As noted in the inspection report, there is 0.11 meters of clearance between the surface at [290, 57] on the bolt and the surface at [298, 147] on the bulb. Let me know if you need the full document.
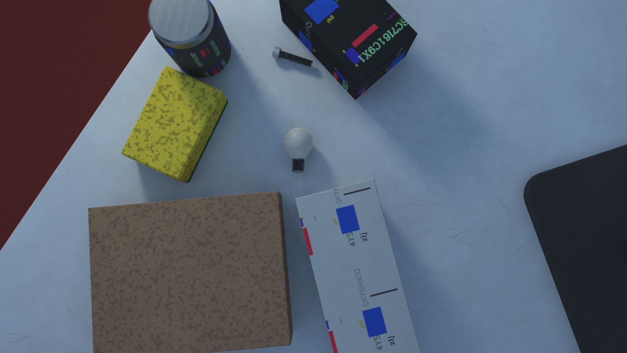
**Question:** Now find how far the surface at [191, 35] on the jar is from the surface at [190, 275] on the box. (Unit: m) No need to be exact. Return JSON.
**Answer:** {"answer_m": 0.23}

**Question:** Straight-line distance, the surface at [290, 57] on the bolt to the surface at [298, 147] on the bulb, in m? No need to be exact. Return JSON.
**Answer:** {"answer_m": 0.11}

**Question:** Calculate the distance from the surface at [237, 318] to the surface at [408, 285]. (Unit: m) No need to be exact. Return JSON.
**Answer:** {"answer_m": 0.19}

